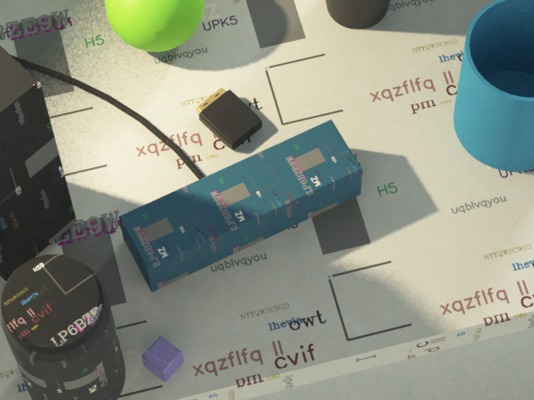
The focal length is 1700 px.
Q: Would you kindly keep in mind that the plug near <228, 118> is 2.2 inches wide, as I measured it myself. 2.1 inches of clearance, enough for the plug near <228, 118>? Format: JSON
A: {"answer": false}
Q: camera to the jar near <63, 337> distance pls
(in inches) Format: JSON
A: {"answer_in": 53.7}
